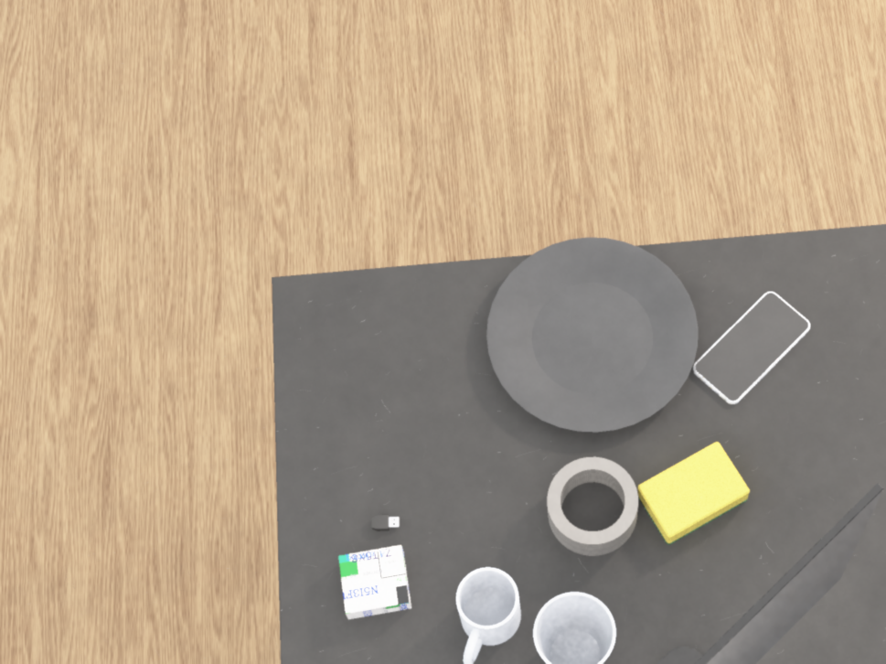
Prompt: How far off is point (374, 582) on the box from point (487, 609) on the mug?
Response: The distance is about 0.4 feet.

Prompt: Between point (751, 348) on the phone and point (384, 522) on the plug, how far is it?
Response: Close to 1.6 feet.

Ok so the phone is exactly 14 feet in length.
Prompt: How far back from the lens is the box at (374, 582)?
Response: Roughly 6.8 feet.

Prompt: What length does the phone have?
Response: That 14 feet doesn't fit this picture. I'd estimate 0.5 feet.

